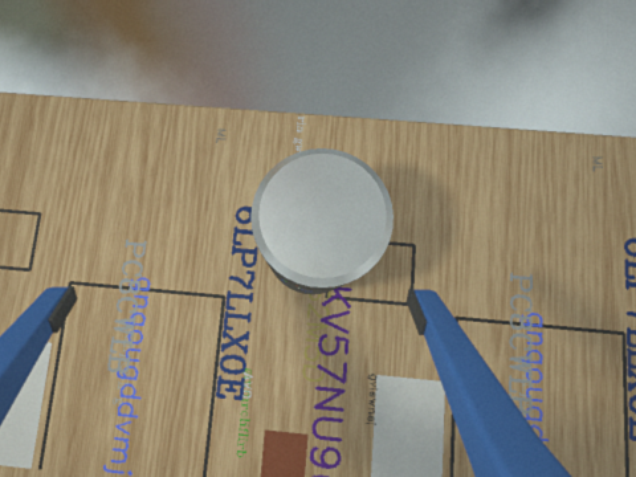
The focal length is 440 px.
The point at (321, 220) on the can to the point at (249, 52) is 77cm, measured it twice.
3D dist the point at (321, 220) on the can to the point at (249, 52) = 77cm
